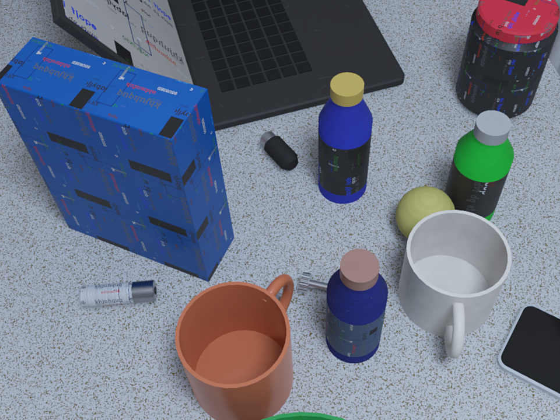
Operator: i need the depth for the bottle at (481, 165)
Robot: around 62.7 cm
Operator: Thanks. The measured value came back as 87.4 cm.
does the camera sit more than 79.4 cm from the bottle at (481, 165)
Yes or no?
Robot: yes
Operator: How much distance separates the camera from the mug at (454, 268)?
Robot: around 93.6 cm
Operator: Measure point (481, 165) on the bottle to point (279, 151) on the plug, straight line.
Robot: around 30.1 cm
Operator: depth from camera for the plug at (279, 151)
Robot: around 103.4 cm
